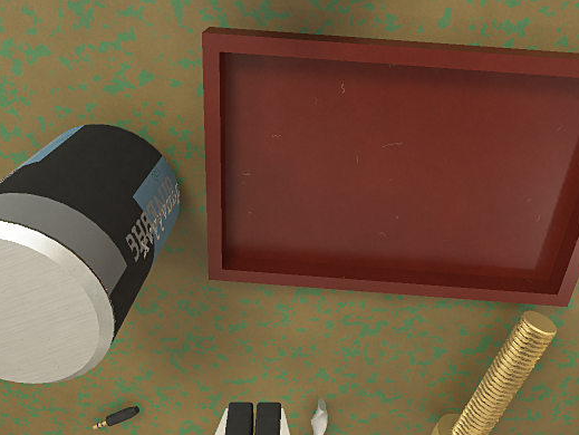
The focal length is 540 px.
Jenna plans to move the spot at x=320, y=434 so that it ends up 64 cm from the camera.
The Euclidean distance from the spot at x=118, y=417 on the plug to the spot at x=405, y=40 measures 30 cm.
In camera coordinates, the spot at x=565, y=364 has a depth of 32.9 cm.
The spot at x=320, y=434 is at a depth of 35.7 cm.
